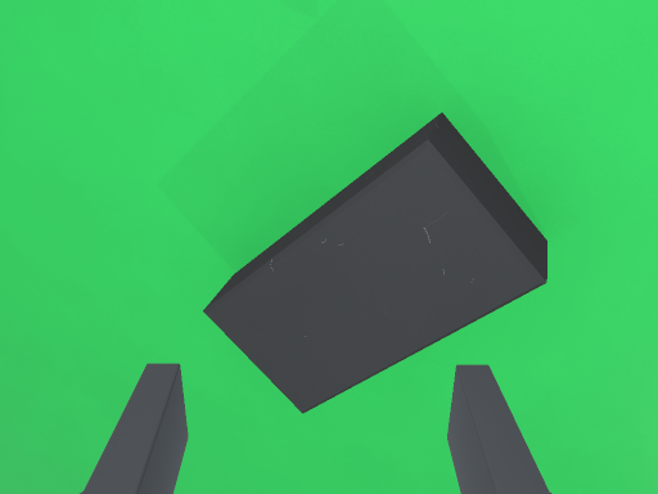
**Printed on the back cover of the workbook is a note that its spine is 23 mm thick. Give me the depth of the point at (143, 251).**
Seen from the camera, the point at (143, 251) lies at a depth of 234 mm.

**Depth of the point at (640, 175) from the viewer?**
The camera sees the point at (640, 175) at a depth of 168 mm.

